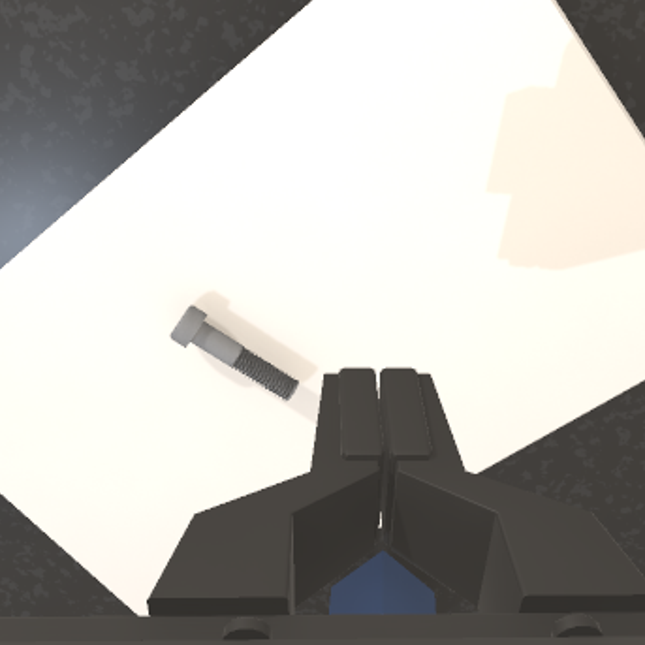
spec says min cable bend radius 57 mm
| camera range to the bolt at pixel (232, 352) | 164 mm. |
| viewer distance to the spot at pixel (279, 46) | 139 mm. |
